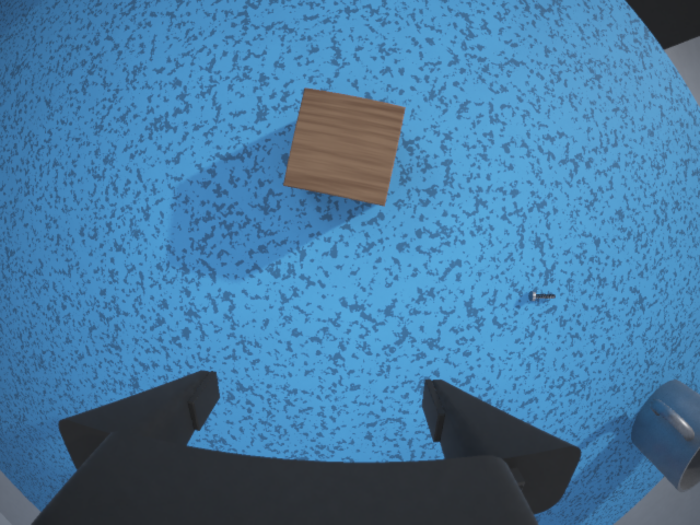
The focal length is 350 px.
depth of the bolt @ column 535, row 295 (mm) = 208
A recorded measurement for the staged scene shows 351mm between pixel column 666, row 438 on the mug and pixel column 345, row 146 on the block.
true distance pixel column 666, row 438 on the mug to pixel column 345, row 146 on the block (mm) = 351
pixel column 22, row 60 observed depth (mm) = 183
